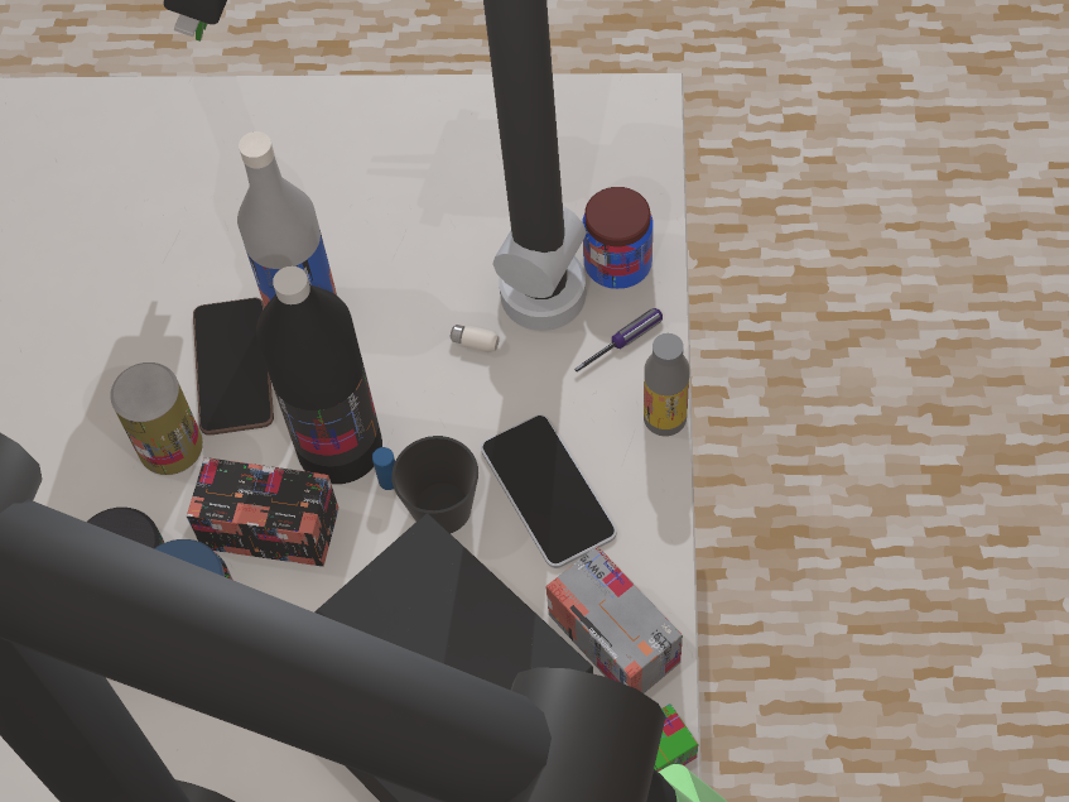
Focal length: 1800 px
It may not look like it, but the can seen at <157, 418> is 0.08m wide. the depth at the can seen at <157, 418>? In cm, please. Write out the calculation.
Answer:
Physical size = 8.0 cm (given)
Endpoints: (126, 433), (187, 403)
Size in the image = √((187 - 126)² + (433 - 403)²) = 68 px
Distance from the camera = focal length × physical size / size in the image = 1800 × 8.0 / 68 = 211.8 cm
